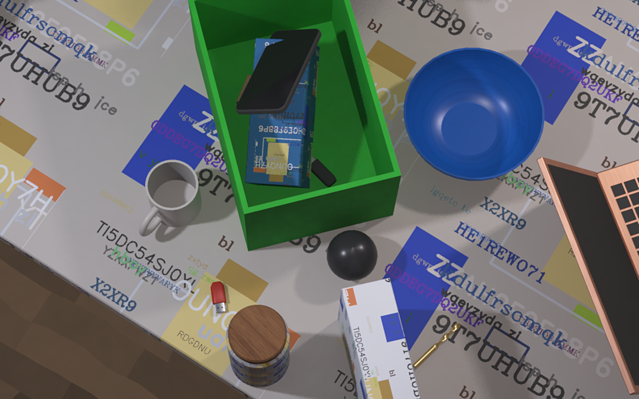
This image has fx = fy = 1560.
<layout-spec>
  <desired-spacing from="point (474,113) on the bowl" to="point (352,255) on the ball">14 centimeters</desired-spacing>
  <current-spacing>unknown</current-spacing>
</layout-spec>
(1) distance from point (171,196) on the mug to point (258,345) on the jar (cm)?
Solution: 31 cm.
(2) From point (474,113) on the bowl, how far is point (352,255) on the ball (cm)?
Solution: 28 cm.
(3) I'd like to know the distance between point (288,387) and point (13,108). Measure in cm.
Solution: 54 cm.
